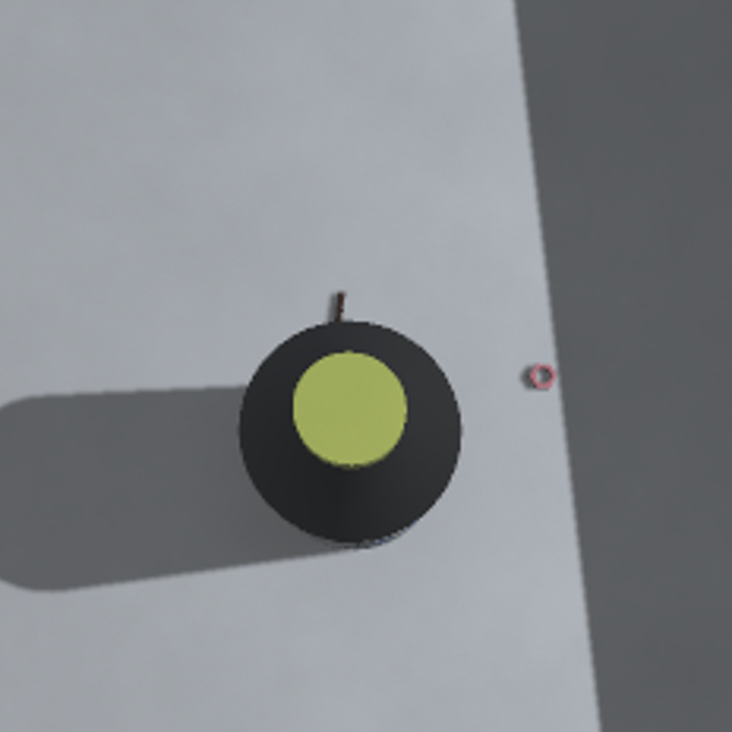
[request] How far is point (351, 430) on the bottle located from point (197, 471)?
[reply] 0.197 meters
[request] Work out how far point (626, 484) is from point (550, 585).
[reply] 0.052 meters
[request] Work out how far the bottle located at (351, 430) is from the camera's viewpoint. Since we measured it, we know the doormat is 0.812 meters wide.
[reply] 0.371 meters
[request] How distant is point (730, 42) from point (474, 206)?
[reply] 0.129 meters
